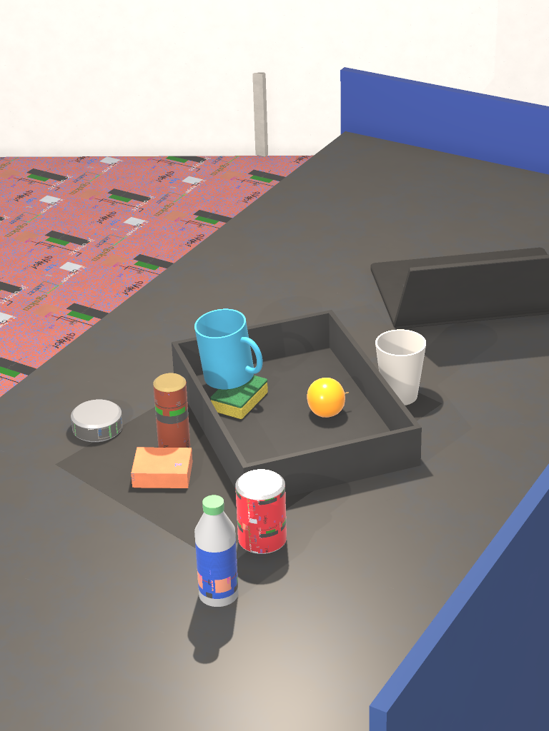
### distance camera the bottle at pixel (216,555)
2.24 metres

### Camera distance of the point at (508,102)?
3.43 metres

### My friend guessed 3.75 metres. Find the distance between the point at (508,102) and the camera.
3.43 metres

